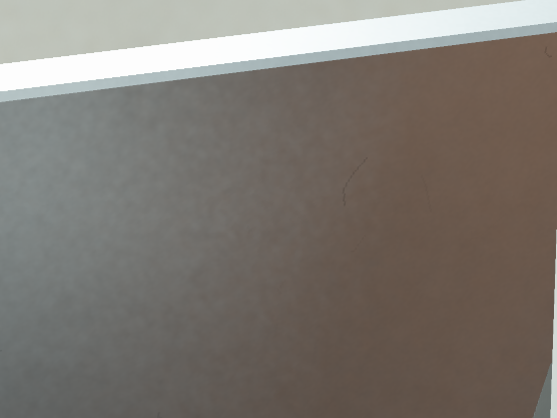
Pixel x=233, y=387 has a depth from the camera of 553 millimeters.
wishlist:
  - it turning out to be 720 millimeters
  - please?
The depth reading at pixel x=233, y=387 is 553 millimeters.
